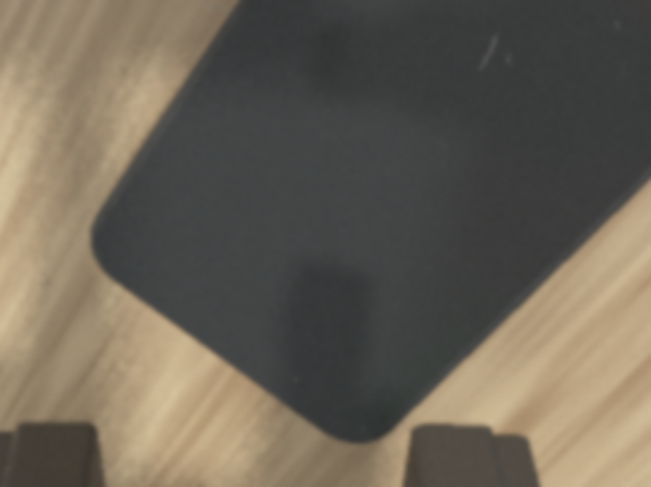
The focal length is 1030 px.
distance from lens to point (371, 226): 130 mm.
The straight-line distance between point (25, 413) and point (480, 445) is 108 mm.
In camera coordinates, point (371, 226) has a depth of 130 mm.
